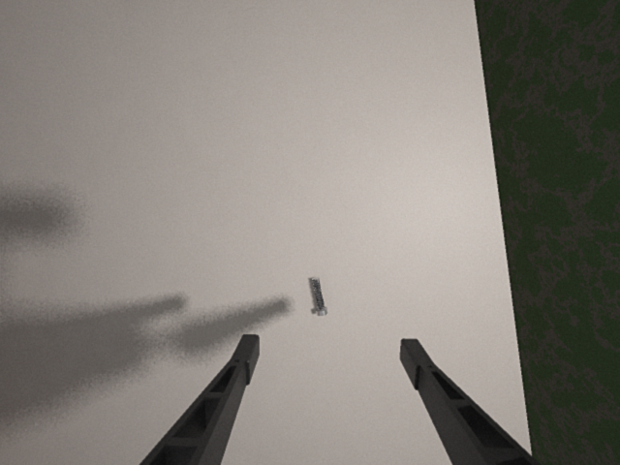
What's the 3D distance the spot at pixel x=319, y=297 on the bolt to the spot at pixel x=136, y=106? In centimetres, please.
~26.3 cm

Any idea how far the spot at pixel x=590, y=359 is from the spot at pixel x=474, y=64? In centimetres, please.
~66.9 cm

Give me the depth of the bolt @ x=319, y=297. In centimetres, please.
~27.5 cm

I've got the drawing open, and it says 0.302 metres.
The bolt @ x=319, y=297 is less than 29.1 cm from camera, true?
nope

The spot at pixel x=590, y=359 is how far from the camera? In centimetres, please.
~61.8 cm

